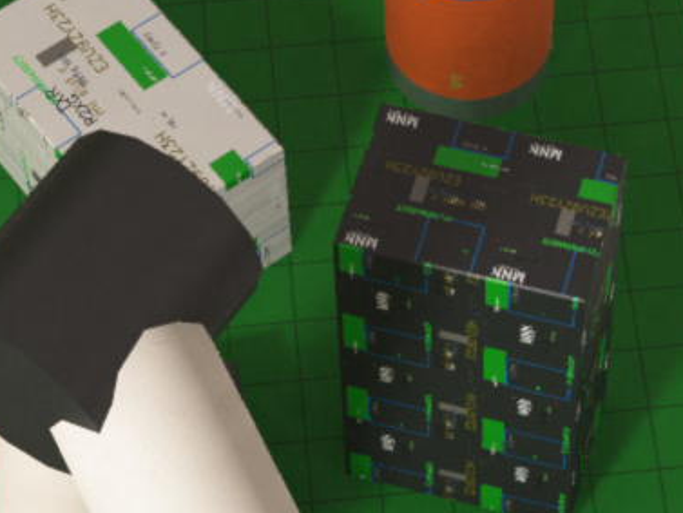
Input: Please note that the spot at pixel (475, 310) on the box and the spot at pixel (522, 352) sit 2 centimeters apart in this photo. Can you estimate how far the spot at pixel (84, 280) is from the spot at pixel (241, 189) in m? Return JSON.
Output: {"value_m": 0.321}
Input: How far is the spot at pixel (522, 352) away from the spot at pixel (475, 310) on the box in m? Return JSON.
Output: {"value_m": 0.02}
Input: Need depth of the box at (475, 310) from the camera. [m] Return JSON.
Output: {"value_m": 0.787}
